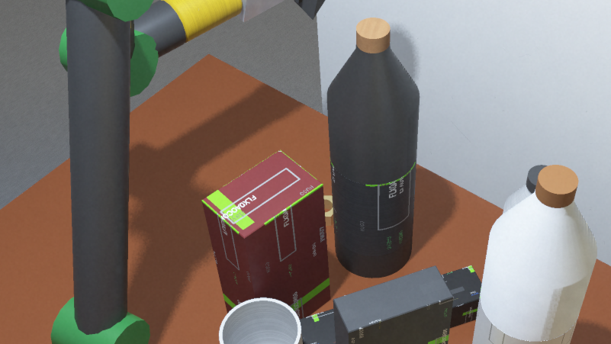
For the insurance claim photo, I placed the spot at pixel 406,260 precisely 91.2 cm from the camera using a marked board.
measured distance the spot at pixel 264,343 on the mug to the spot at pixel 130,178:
29 cm
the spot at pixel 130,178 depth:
102.4 cm
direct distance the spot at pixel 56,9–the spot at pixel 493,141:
137.9 cm
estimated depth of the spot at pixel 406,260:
91.2 cm
